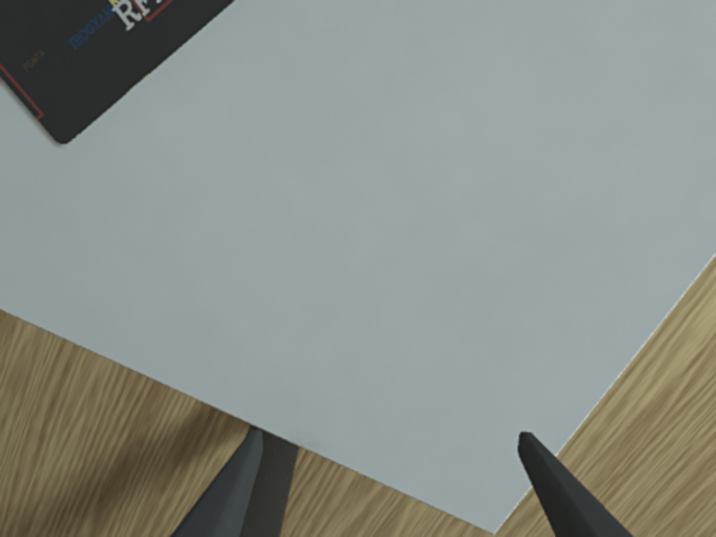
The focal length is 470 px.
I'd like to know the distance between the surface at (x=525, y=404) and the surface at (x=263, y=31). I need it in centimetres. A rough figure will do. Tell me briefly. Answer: Straight line: 16 centimeters.
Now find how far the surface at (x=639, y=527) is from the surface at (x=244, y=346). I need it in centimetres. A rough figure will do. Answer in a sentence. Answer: They're about 122 centimeters apart.
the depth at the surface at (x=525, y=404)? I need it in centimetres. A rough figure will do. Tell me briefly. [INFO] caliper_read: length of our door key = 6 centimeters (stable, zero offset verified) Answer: 18 centimeters.
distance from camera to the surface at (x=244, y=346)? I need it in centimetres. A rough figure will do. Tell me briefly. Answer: 17 centimeters or so.
